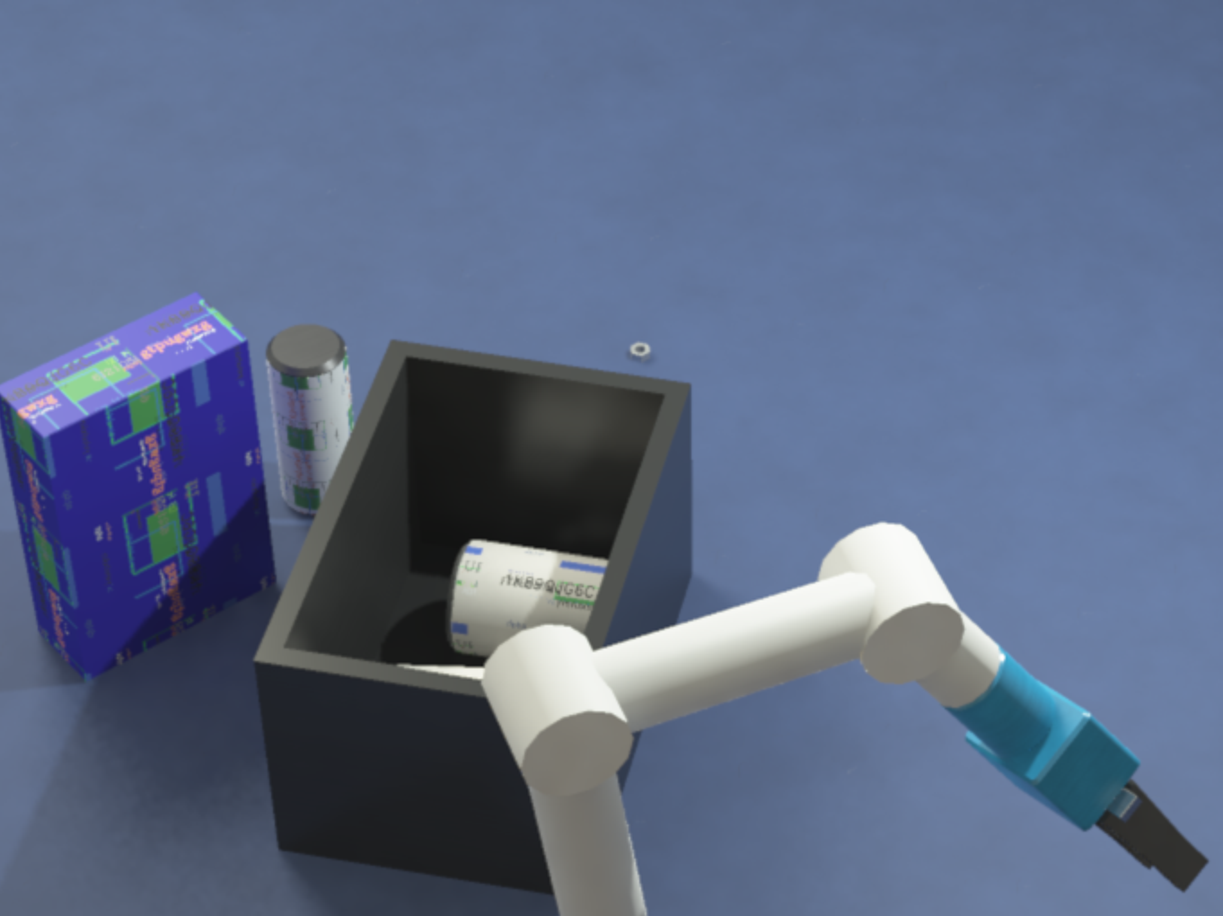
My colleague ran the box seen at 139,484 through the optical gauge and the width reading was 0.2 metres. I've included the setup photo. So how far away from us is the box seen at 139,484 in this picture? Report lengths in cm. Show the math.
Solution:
Actual size = 20.0 cm (your figure)
Opposite edges: (17, 509), (261, 464)
Apparent size = √((261 - 17)² + (509 - 464)²) = 248 px
Focal length ≈ 3710 px
Distance = focal length · actual size / apparent size = 3710 · 20.0 / 248 = 299.2 cm
